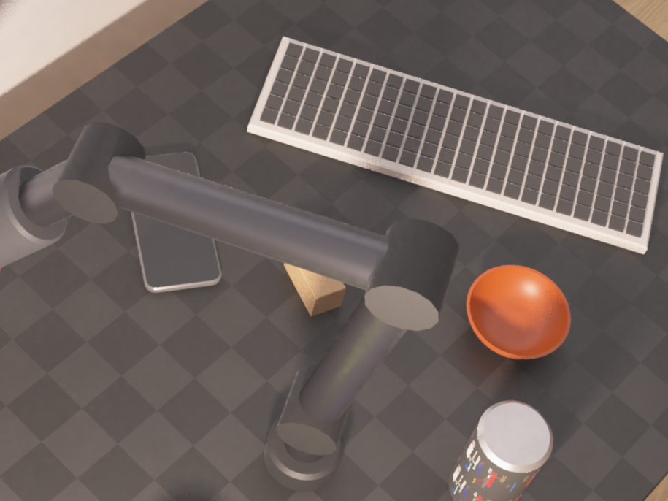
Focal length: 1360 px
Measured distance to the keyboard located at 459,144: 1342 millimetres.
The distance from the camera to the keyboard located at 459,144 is 1342 millimetres.
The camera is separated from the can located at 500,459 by 1060 millimetres.
